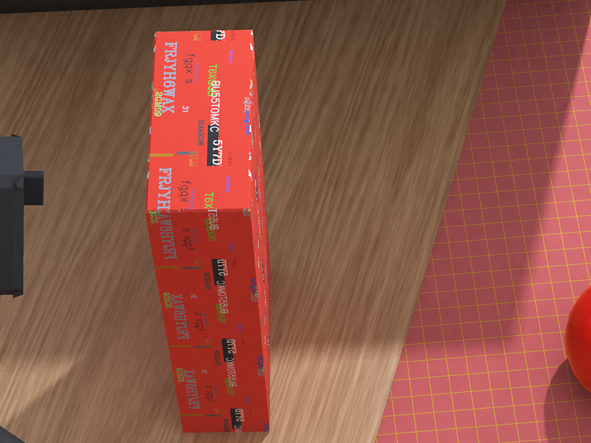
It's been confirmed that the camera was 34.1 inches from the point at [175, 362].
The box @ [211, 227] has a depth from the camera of 30.3 inches.
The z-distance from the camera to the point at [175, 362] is 34.1 inches.
